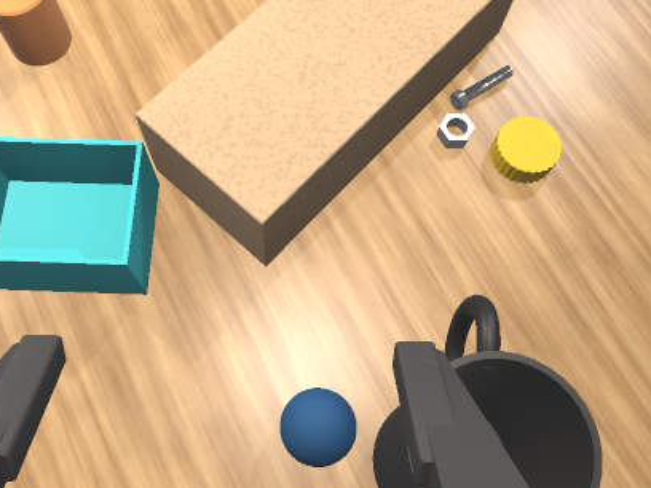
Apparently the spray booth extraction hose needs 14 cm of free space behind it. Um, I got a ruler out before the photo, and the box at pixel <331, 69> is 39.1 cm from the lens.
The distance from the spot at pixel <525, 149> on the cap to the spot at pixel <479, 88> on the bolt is 5.5 cm.
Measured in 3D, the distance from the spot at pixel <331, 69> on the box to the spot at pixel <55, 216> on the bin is 19.5 cm.
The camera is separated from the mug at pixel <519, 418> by 34.5 cm.
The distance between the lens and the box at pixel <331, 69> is 39.1 cm.
